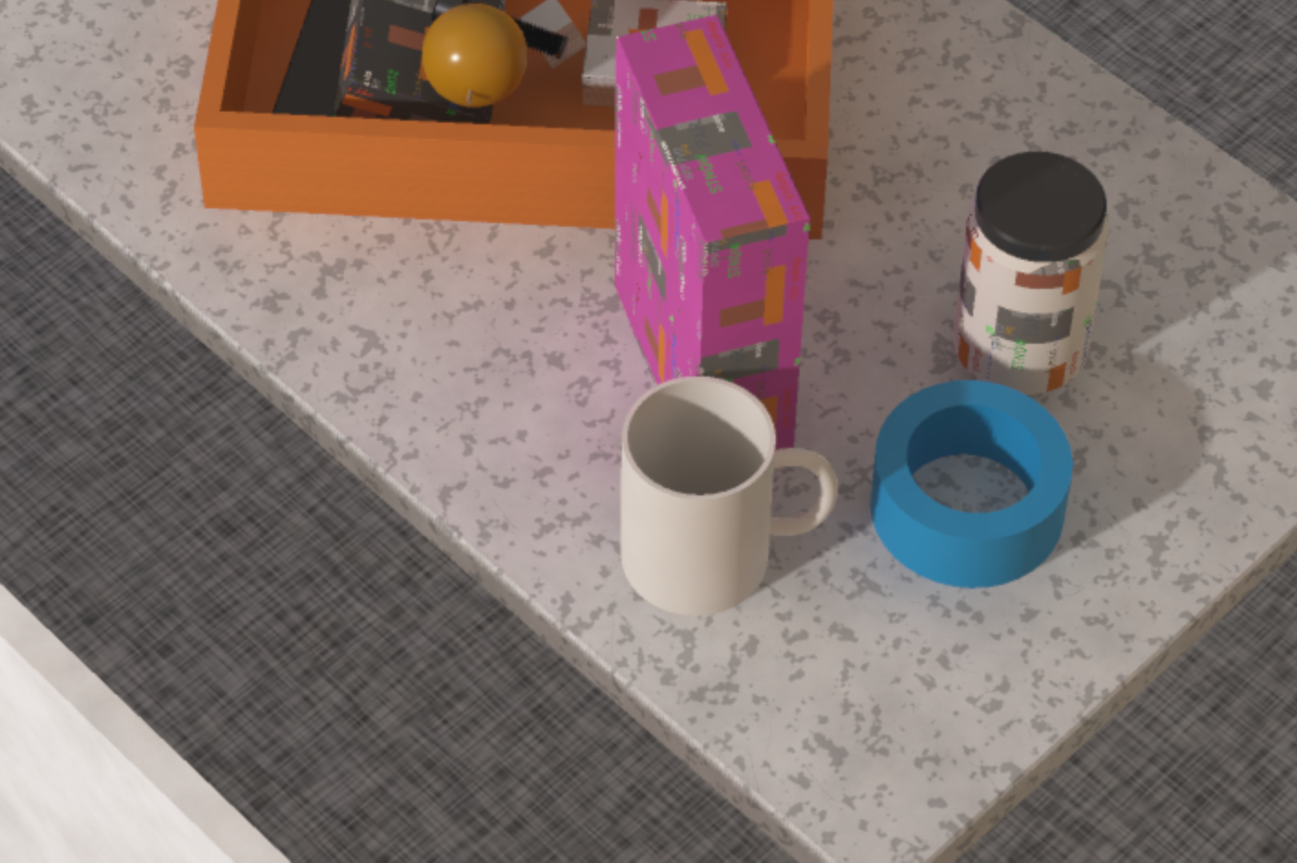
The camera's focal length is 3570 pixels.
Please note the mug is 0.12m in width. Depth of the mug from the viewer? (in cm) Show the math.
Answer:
Physical size = 12.0 cm (as stated)
Edges: (623, 567), (771, 420)
Apparent size = √((771 - 623)² + (567 - 420)²) = 209 px
Depth = focal length · physical size / apparent size = 3570 · 12.0 / 209 = 205.0 cm
